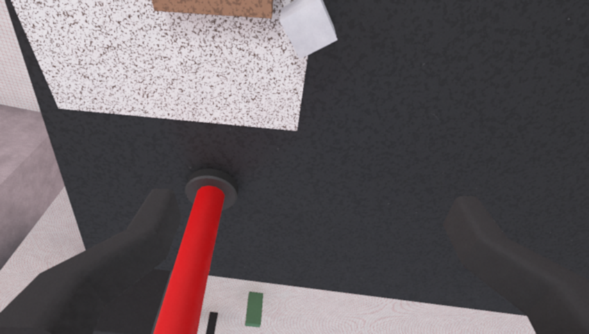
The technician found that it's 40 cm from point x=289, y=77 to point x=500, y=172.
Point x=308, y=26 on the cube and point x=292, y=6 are 3.4 cm apart.
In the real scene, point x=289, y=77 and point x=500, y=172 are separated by 40 cm, point to point.
